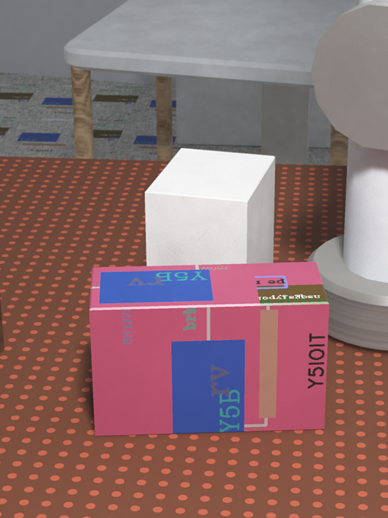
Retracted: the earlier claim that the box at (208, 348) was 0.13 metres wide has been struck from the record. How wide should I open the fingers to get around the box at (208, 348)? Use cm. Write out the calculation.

Distance ≈ 63.0 cm
Opposite edges: (91, 351), (326, 345)
Span in pixels = sqrt((326 - 91)^2 + (351 - 345)^2) = 235 px
Focal length ≈ 1300 px
True span = distance * span in pixels / focal length = 63.0 * 235 / 1300 = 11.4 cm
